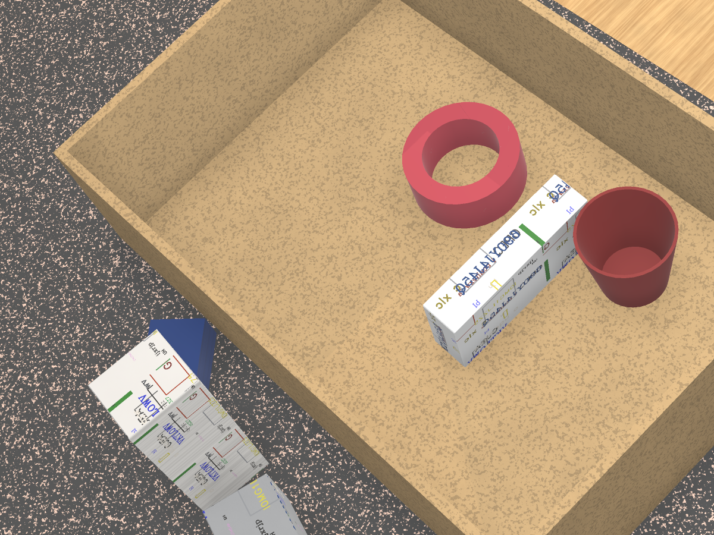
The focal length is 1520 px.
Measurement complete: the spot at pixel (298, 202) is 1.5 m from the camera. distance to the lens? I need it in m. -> 1.5 m
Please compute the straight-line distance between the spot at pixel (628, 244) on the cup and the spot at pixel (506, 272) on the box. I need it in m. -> ~0.14 m
